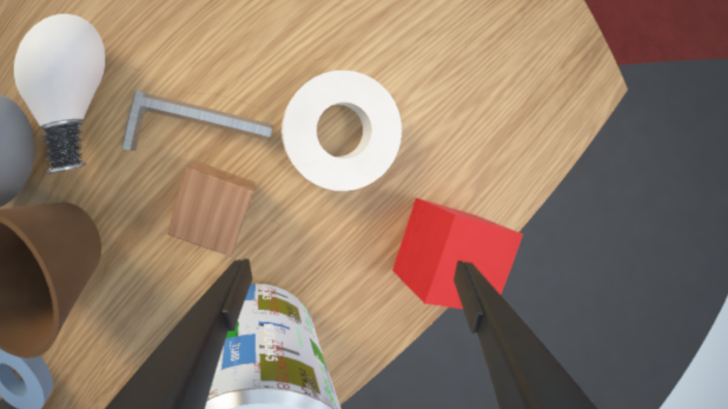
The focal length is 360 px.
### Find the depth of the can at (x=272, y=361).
approximately 138 mm

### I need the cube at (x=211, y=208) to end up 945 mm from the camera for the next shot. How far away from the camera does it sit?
approximately 168 mm

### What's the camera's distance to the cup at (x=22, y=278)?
approximately 144 mm

